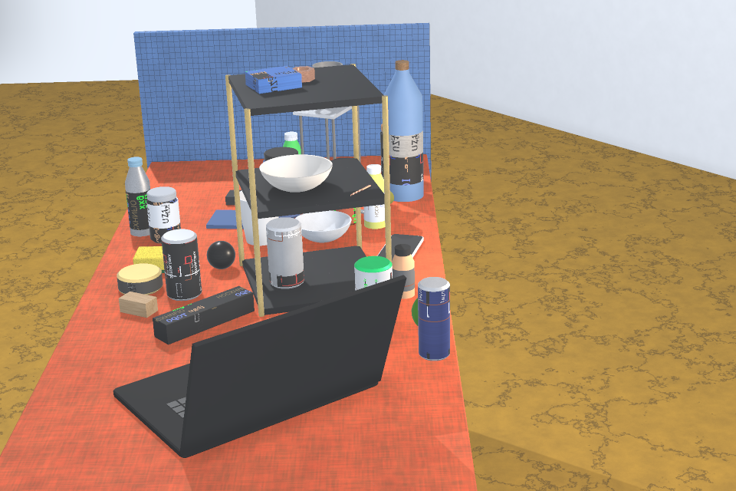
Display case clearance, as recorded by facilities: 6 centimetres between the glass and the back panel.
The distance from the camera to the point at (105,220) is 485 centimetres.
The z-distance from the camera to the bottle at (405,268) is 223 centimetres.
